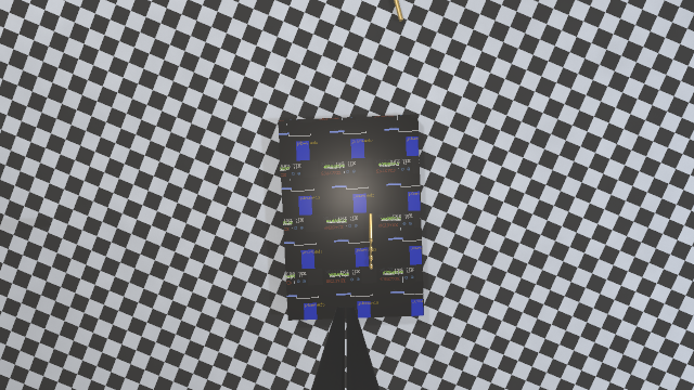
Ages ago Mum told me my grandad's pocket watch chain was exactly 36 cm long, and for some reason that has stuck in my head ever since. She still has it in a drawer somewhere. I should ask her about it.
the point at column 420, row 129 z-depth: 25.6 cm
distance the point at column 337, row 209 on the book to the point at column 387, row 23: 18 cm
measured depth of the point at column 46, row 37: 25.5 cm
